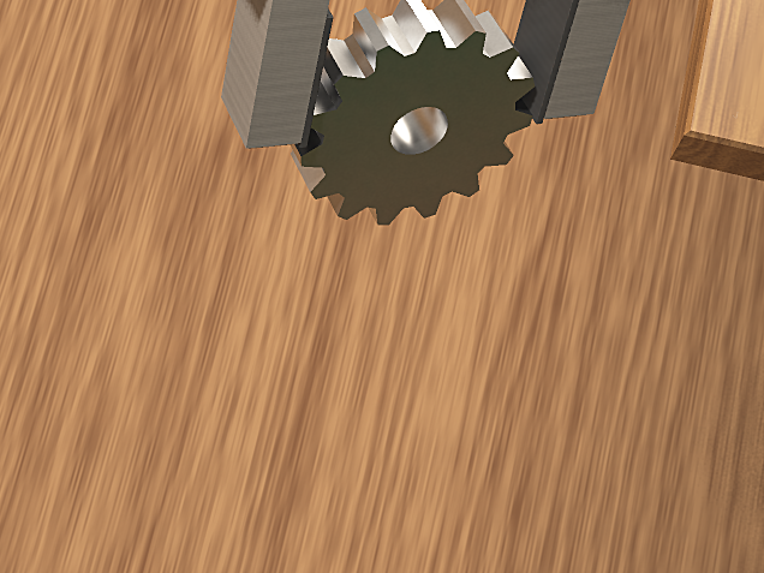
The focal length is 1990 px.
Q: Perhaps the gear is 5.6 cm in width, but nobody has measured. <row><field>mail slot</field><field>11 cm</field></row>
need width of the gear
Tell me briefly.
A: Approximately 5.5 cm.
